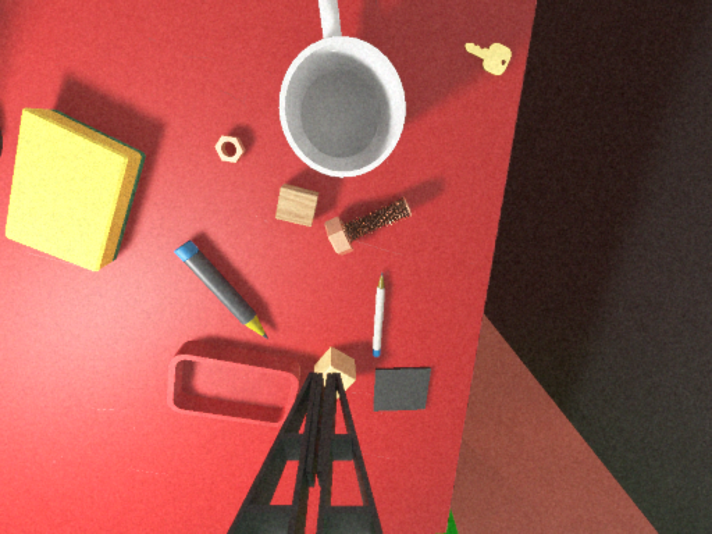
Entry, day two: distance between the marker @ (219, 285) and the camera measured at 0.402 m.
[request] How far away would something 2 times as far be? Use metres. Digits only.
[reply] 0.804
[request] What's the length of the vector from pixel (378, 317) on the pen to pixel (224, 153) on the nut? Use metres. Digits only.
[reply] 0.282
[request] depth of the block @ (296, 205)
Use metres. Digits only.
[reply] 0.363
